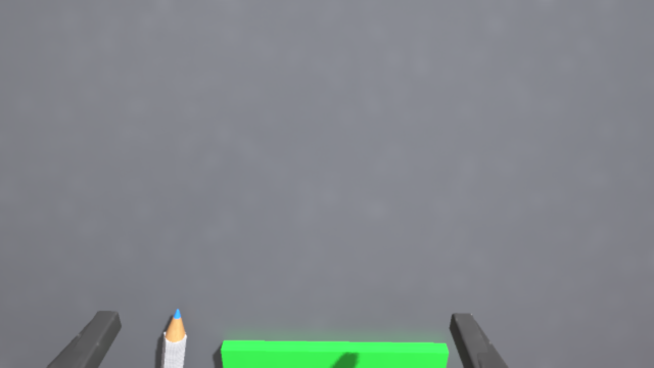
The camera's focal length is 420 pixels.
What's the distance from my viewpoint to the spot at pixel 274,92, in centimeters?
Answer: 14.1 cm
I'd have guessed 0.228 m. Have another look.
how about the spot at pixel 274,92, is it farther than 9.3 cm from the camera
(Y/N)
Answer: Y
